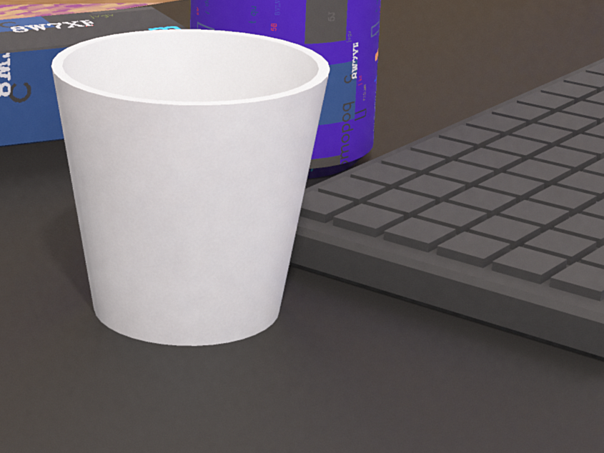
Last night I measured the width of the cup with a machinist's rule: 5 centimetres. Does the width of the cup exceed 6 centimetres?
No
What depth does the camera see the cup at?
37 centimetres from the camera.
